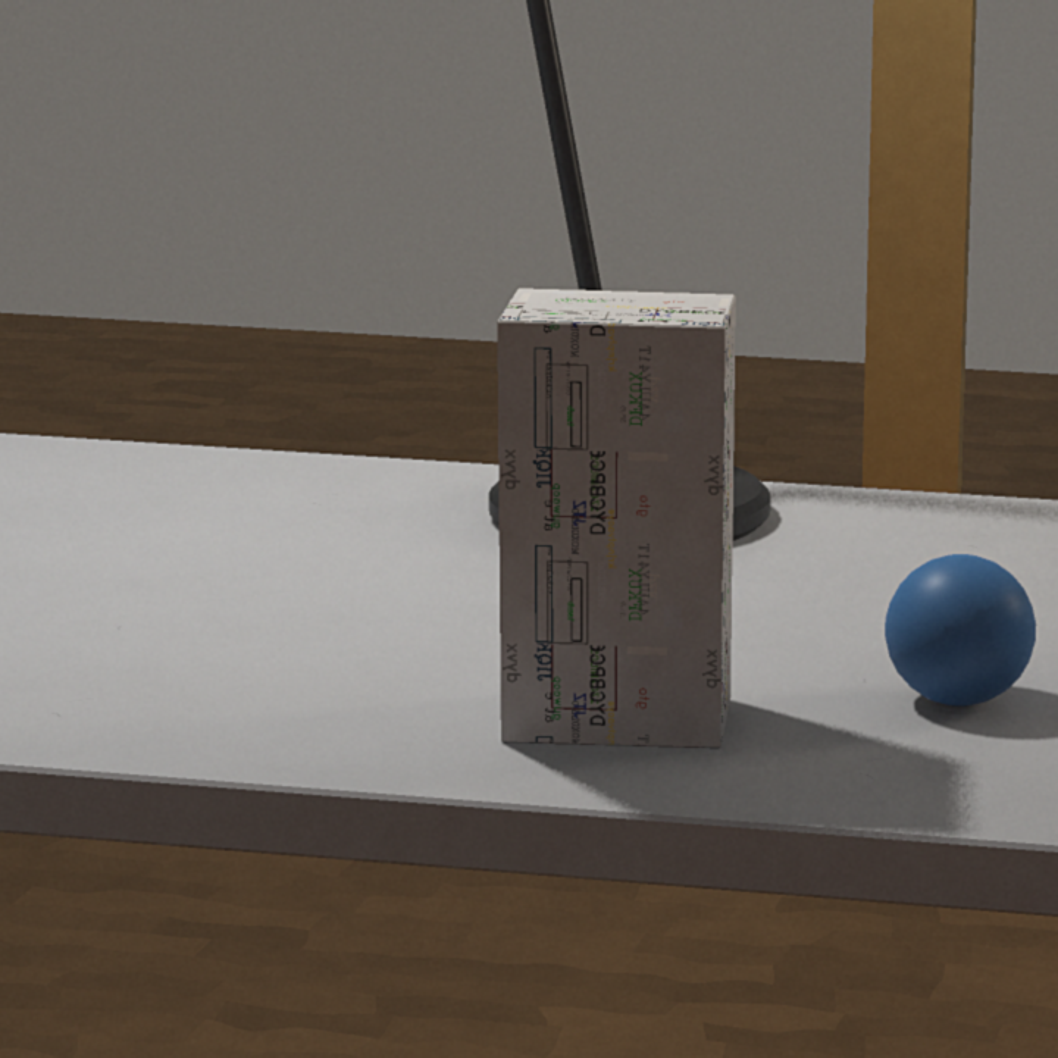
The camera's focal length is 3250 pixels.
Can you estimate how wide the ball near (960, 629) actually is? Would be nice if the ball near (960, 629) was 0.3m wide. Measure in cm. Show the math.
Depth ≈ 141.2 cm
Edge pixels: (885, 630), (1035, 630)
Size in the image = 1035 - 885 = 150 px
Actual size = depth · size in the image / focal length = 141.2 · 150 / 3250 = 6.5 cm
